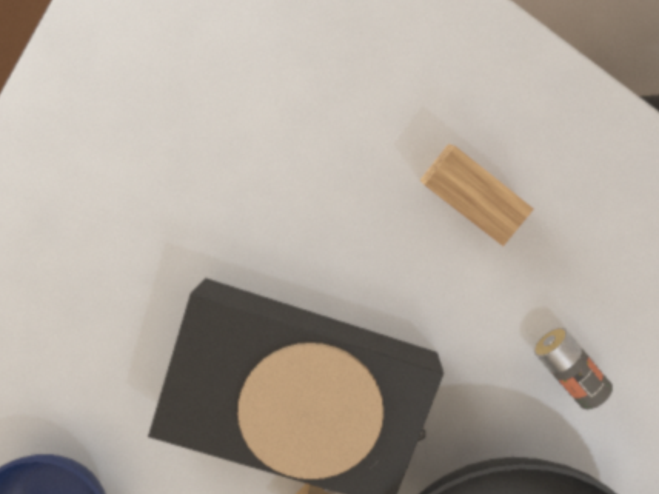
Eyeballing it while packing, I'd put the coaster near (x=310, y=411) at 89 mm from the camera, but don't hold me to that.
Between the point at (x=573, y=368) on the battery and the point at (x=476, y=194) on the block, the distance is 129 mm.
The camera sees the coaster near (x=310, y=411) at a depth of 369 mm.
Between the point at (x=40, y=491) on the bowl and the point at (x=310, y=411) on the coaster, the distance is 206 mm.
